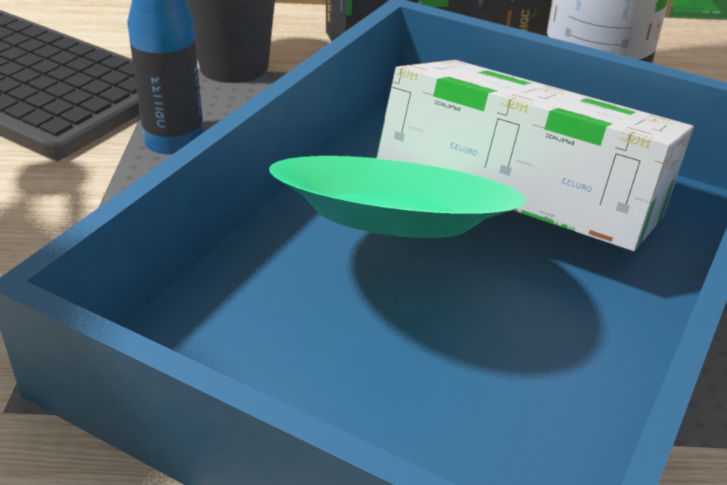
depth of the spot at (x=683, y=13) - 268 centimetres
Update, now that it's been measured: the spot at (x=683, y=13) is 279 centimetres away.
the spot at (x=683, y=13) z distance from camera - 279 centimetres
